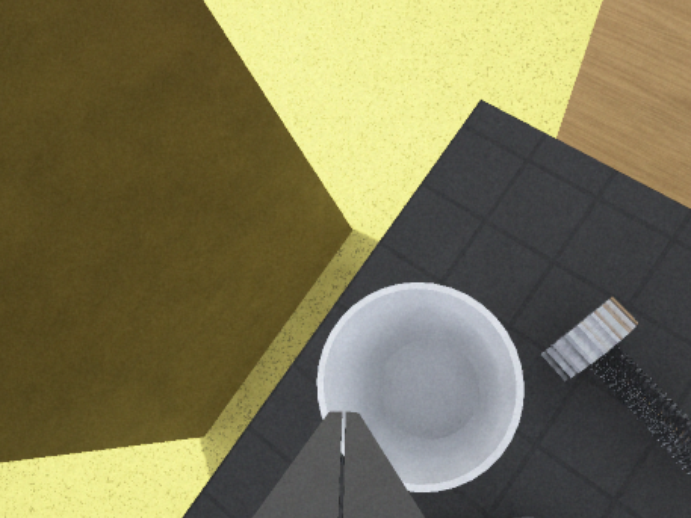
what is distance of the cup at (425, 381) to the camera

~13.3 inches.

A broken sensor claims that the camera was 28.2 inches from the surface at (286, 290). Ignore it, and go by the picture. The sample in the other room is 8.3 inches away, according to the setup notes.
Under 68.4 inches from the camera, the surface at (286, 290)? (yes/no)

Yes.

